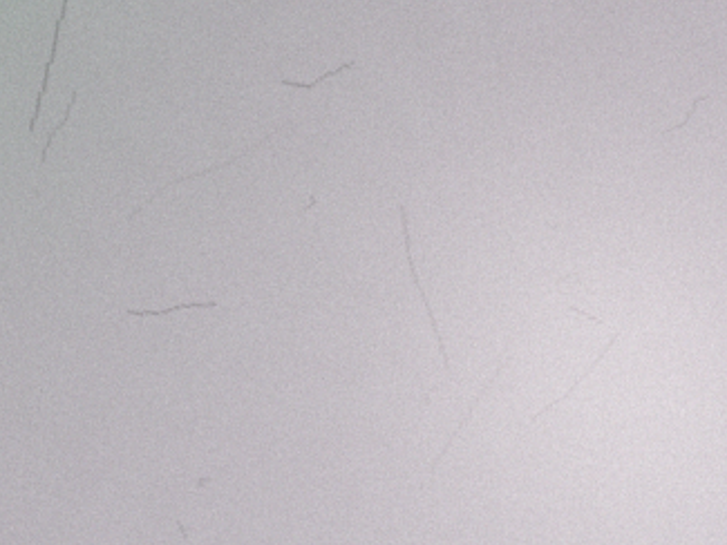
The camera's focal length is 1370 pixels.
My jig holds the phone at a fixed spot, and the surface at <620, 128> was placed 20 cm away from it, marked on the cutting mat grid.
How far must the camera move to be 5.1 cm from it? 14.9 cm
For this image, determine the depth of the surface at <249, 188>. around 19.3 cm
